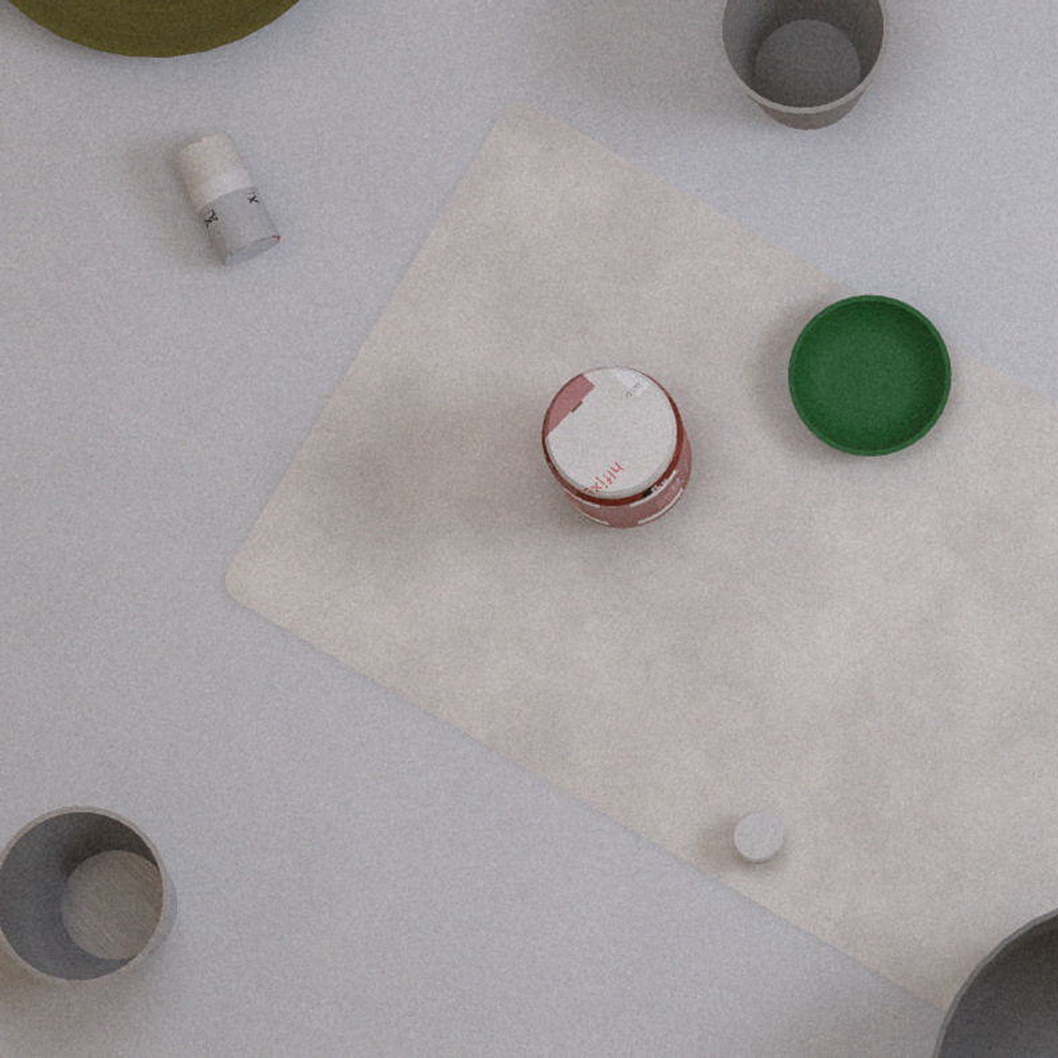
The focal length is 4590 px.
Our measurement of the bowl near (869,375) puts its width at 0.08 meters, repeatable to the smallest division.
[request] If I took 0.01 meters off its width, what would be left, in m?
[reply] 0.07 meters
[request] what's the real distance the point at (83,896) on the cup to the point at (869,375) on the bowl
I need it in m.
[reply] around 0.46 meters
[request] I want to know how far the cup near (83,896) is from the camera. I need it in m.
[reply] around 2.24 meters
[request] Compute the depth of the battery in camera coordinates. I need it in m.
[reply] around 2.25 meters
